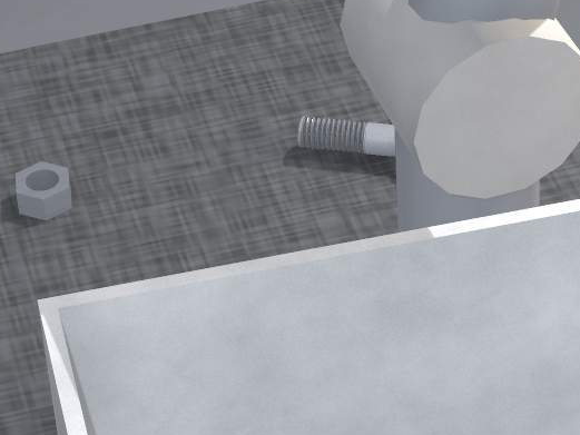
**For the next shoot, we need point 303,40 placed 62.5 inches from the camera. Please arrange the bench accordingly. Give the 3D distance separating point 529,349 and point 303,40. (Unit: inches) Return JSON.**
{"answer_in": 17.7}

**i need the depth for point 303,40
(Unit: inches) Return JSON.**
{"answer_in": 54.9}

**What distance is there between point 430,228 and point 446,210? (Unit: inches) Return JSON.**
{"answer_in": 5.5}

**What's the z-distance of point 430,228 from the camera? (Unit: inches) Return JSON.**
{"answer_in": 36.8}

